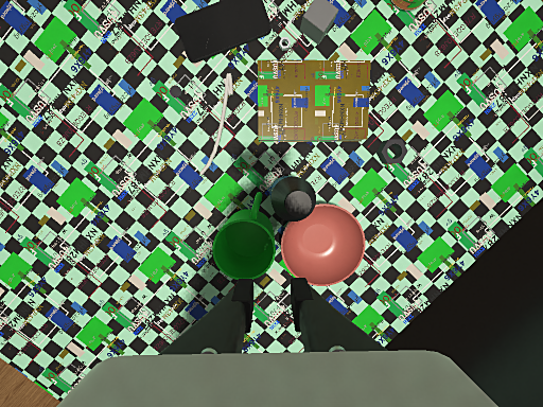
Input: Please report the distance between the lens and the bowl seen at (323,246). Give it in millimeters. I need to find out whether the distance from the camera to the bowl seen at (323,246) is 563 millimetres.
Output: 441 millimetres
